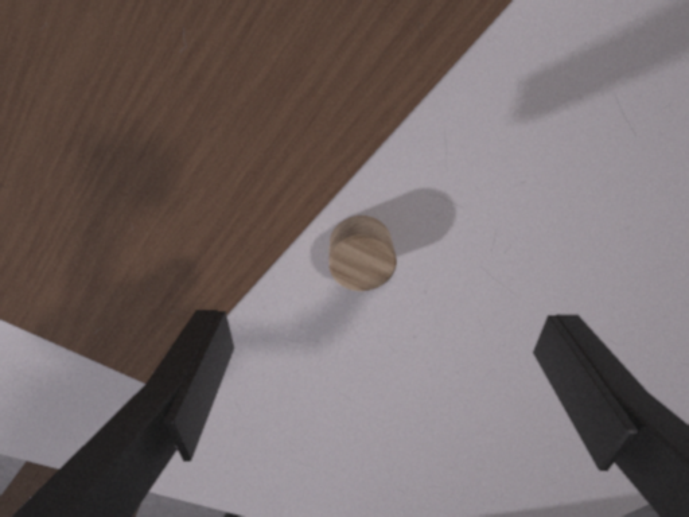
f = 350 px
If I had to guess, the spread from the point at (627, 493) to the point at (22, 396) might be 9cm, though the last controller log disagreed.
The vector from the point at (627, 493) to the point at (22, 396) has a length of 54cm.
